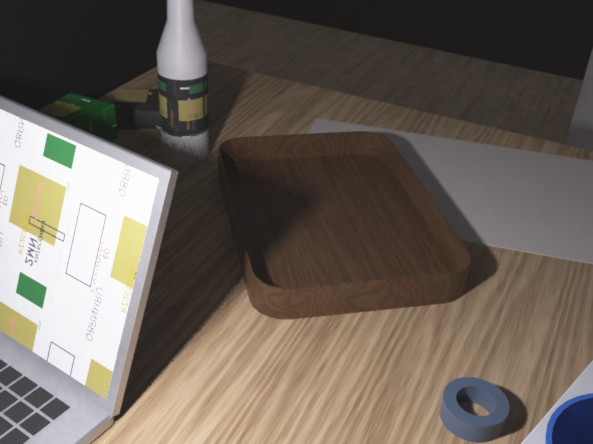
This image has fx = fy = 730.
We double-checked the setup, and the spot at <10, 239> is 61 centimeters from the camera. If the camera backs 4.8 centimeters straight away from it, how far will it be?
65.8 centimeters
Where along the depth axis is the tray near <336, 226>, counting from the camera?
81.7 centimeters
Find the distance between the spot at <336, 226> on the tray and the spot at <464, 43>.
343.2 centimeters
